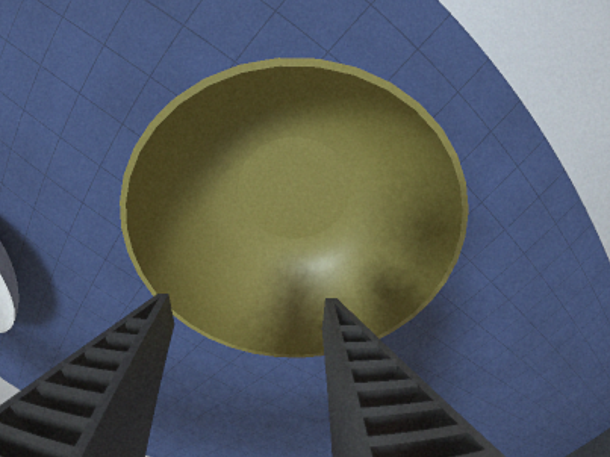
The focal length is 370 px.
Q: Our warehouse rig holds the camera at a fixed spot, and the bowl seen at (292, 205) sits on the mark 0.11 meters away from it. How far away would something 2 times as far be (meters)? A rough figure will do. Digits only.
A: 0.22
